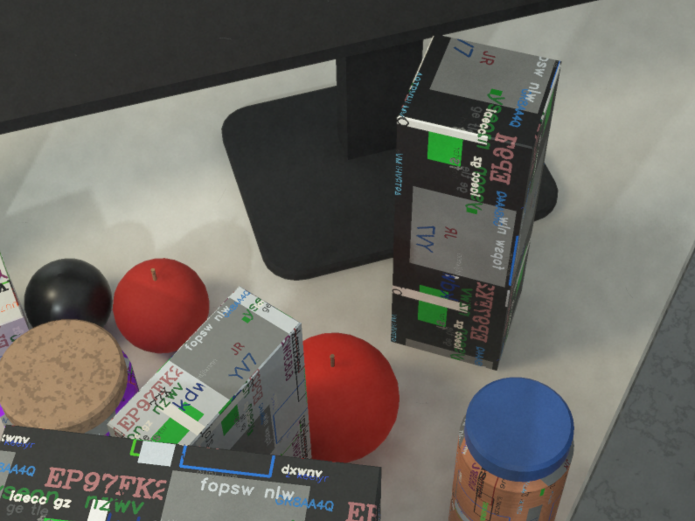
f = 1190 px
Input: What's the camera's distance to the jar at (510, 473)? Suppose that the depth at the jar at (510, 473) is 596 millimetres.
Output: 596 millimetres
